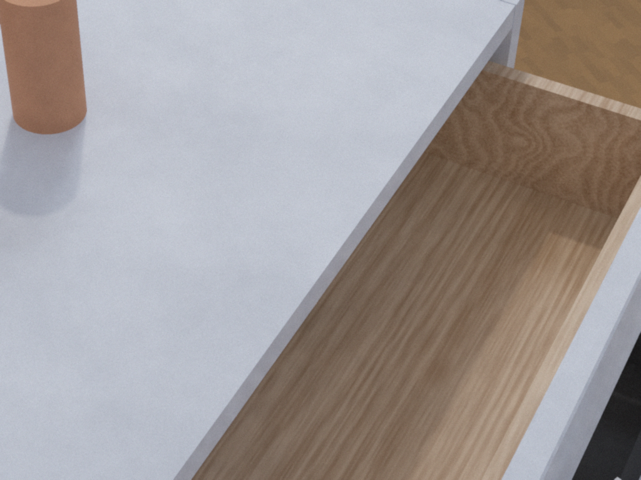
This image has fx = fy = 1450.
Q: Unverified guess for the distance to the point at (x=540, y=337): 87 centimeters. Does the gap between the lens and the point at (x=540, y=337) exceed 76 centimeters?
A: Nope.
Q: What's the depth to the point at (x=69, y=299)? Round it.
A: 50 centimeters.
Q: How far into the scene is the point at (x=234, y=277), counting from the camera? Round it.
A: 51 centimeters.
